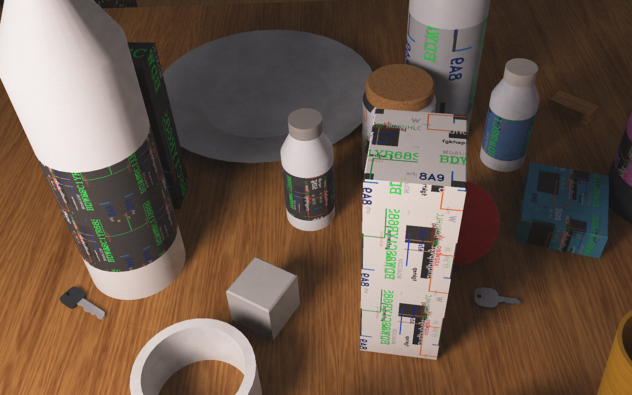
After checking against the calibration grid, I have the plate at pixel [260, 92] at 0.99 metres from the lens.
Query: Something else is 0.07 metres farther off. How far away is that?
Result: 1.06 metres
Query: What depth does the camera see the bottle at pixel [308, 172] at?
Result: 0.72 metres
